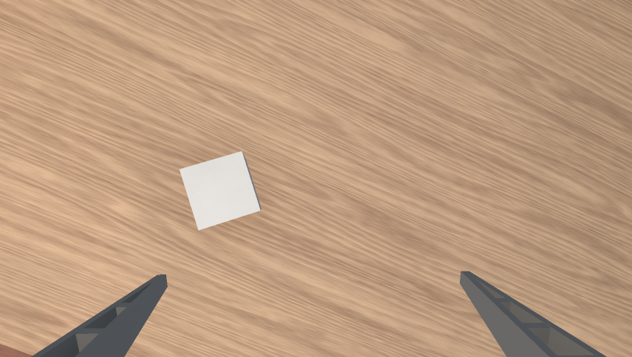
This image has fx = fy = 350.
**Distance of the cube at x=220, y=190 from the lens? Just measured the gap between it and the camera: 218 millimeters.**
218 millimeters

